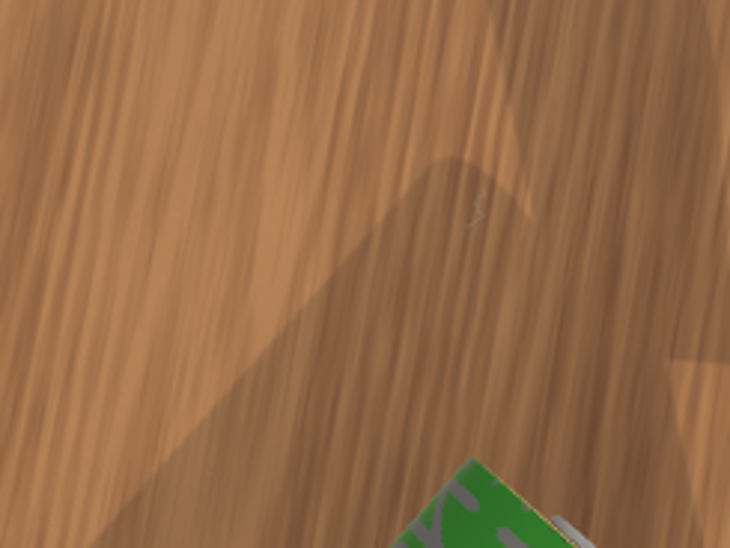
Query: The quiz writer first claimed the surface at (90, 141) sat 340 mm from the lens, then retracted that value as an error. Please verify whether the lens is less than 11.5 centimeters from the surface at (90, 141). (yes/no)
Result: no
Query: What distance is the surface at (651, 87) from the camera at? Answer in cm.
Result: 16.7 centimeters
